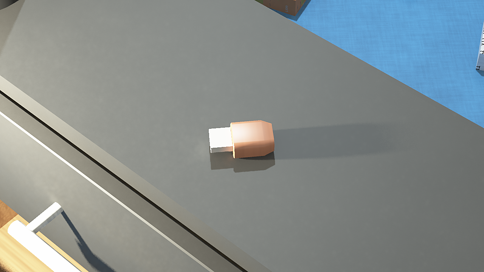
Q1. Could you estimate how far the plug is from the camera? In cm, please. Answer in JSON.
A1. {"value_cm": 50.5}

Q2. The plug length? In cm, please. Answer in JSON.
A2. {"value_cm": 3.6}

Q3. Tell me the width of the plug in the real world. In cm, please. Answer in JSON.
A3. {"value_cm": 2.1}

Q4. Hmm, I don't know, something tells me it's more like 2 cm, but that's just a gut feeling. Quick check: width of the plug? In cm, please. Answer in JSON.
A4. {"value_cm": 2.1}

